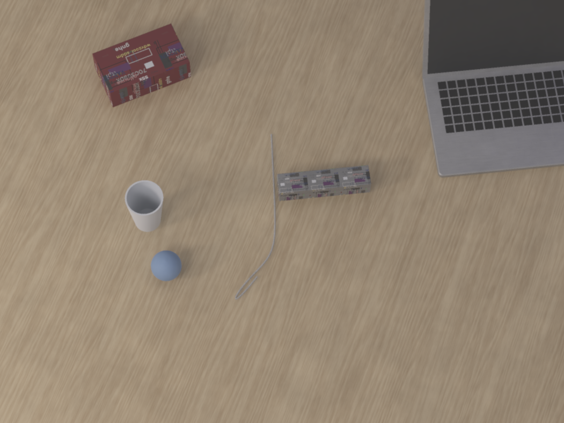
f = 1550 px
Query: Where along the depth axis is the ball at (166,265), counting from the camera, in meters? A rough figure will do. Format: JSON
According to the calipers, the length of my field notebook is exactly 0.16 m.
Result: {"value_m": 2.8}
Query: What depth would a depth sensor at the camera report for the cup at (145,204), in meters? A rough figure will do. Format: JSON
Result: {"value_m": 2.9}
